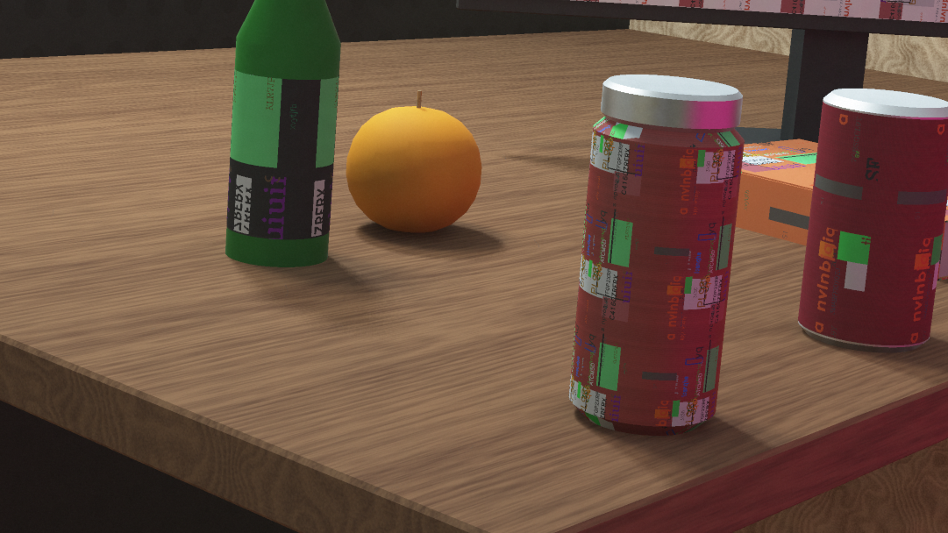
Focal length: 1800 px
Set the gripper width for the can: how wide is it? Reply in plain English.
That'd be about 6.4 cm.
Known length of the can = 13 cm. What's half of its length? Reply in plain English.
It works out to 6.5 cm.
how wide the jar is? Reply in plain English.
6.1 cm wide.
